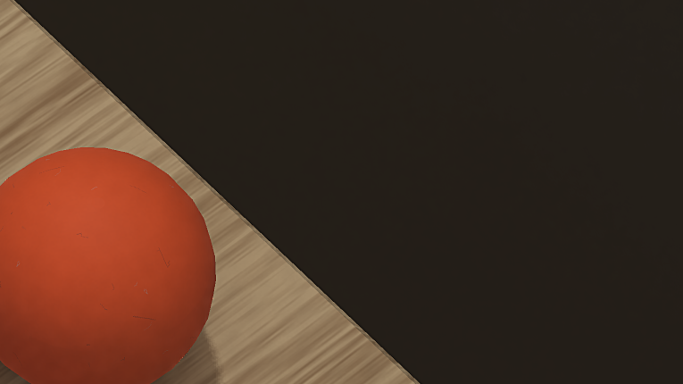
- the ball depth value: 75.7 centimeters
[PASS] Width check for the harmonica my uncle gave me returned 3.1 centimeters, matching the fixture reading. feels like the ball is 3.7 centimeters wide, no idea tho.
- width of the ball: 5.6 centimeters
